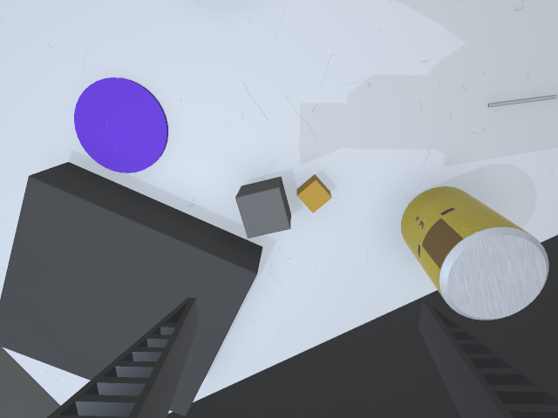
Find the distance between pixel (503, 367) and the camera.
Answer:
13.1 centimetres
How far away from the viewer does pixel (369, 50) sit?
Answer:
31.1 centimetres
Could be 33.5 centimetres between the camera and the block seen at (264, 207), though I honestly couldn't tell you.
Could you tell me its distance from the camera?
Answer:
31.9 centimetres
